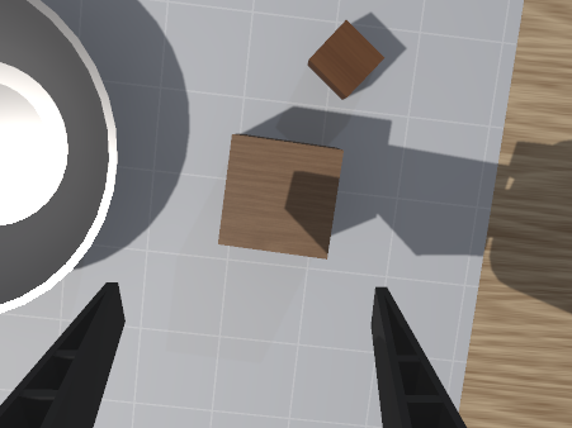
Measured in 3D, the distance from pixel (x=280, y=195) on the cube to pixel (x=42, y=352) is 13.6 cm.
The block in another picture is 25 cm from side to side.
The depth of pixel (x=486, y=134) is 25.6 cm.
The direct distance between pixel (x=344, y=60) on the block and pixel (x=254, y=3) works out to 4.9 cm.
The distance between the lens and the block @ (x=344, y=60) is 23.2 cm.
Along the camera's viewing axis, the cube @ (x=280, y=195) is 21.9 cm out.
